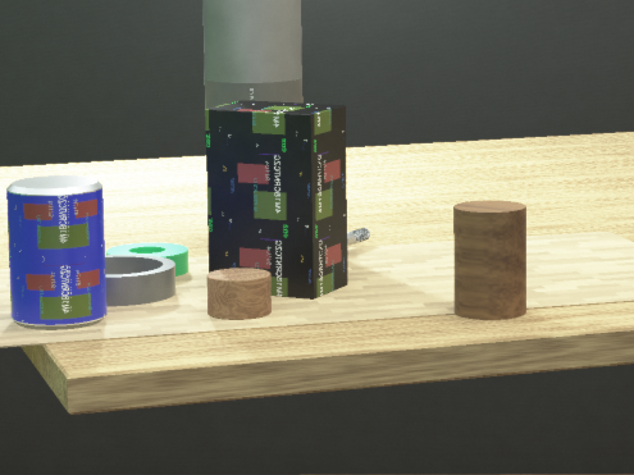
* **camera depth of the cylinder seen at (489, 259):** 1.8 m
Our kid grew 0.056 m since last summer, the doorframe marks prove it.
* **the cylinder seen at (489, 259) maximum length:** 0.1 m
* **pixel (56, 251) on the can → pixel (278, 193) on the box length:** 0.2 m
